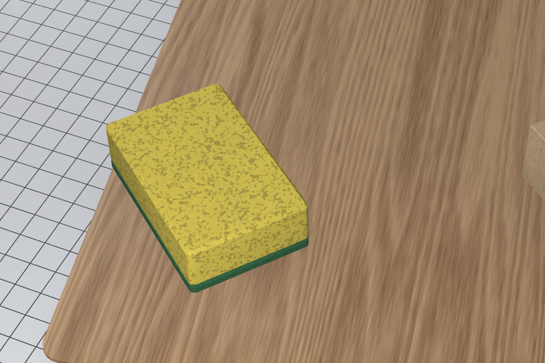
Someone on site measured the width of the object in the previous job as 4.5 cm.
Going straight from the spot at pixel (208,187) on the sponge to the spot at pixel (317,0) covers 21.3 cm.
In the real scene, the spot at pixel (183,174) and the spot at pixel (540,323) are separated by 21.2 cm, point to point.
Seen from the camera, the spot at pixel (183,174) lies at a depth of 81 cm.
